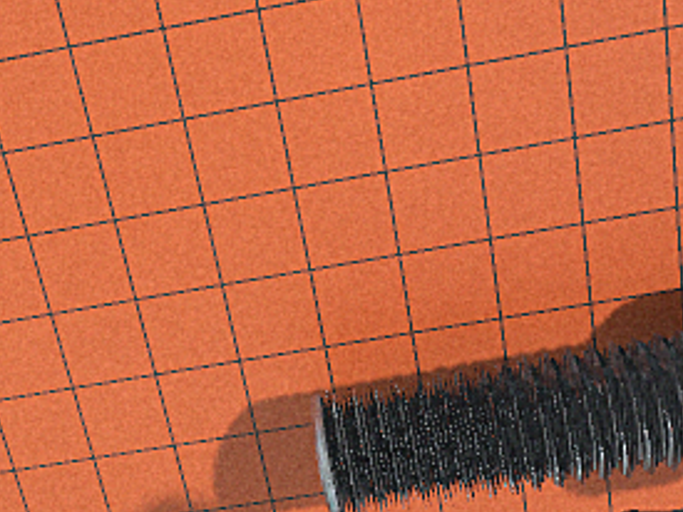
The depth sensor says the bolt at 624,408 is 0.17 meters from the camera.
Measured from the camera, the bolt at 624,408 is 0.17 meters away.
